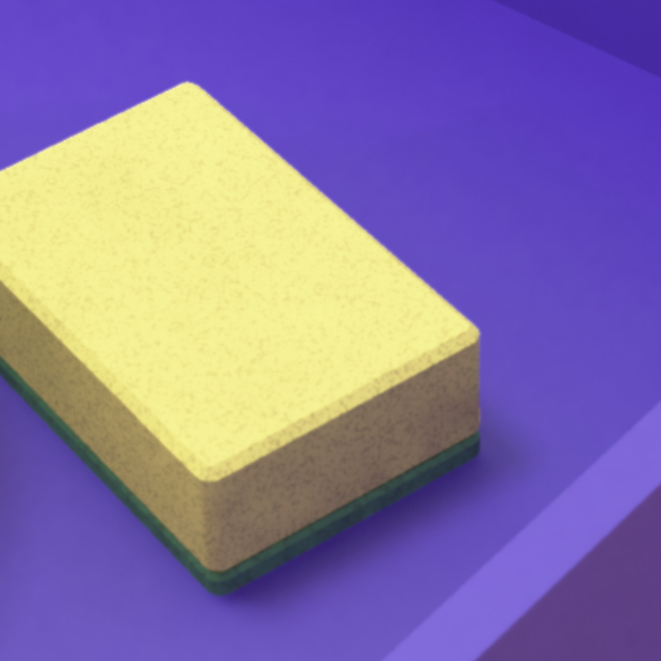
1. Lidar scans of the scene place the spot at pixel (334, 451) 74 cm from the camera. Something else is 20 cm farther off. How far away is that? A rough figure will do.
That comes to 94 cm.
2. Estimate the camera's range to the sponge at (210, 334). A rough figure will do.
75 cm.
